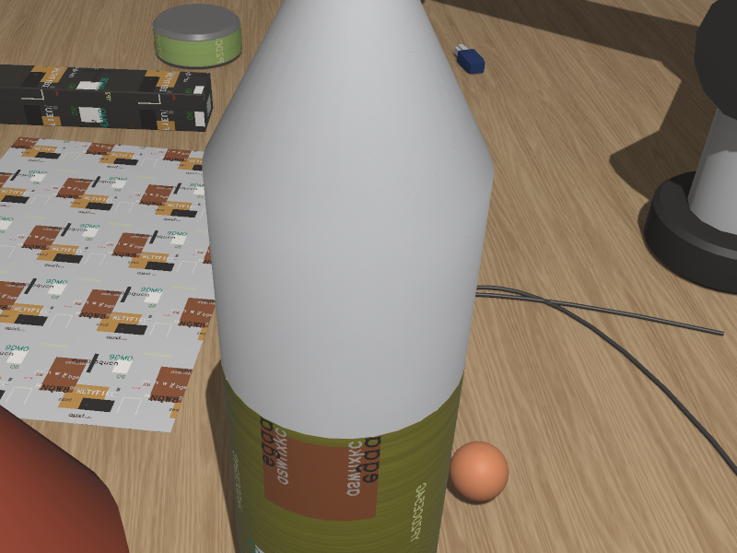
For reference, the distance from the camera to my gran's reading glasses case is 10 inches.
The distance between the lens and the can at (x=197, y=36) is 32 inches.
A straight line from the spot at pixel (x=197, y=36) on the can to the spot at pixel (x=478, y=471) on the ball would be 21 inches long.
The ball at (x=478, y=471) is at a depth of 17 inches.
